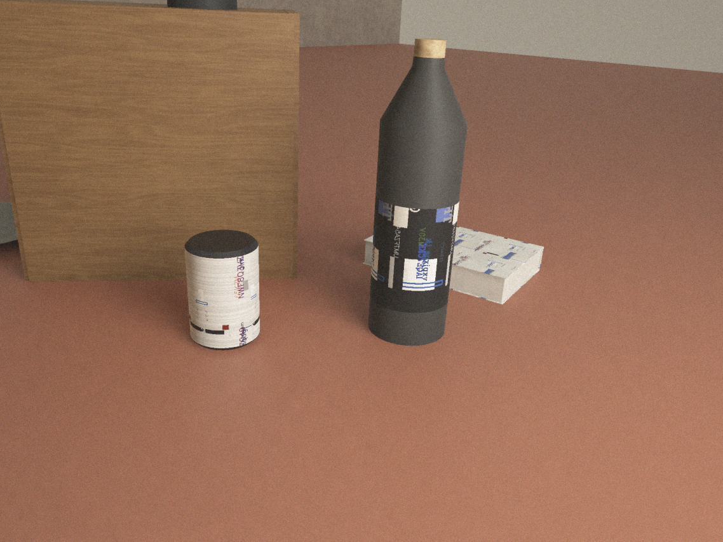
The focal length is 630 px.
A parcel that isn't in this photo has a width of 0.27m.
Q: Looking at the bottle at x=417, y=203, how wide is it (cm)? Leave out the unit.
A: 8.4
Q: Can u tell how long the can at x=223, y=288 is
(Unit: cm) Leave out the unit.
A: 12.4
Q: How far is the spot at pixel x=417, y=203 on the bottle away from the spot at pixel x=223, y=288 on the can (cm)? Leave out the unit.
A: 21
